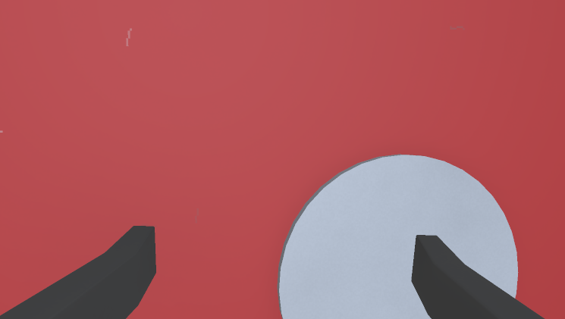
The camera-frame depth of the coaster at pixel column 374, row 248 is 0.169 m.
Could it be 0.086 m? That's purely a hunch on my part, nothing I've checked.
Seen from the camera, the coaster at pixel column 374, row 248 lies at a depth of 0.169 m.
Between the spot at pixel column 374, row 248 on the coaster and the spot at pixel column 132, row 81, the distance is 0.096 m.
